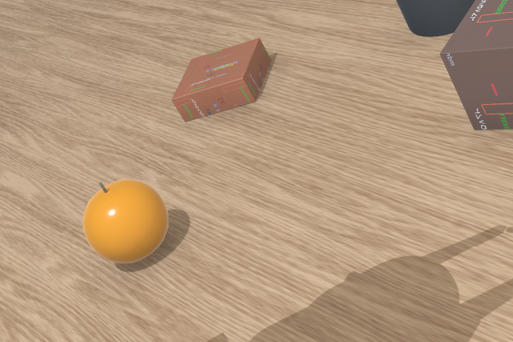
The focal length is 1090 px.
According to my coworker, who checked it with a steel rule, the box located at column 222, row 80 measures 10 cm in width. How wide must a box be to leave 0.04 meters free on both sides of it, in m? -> 0.18 meters.
